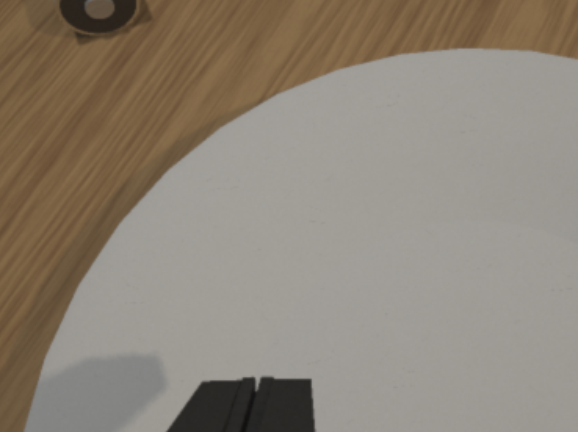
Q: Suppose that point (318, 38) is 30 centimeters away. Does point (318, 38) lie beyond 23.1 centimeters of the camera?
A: yes
